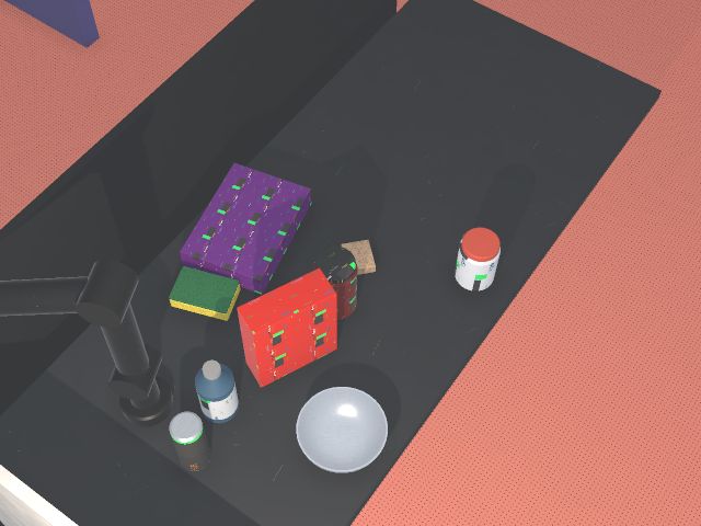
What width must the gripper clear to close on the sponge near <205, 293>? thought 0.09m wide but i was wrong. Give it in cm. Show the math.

Depth ≈ 184.3 cm
Endpoints: (199, 312), (209, 273)
Apparent size = √((209 - 199)² + (312 - 273)²) = 40 px
Focal length ≈ 990 px
True size = depth · apparent size / focal length = 184.3 · 40 / 990 = 7.4 cm
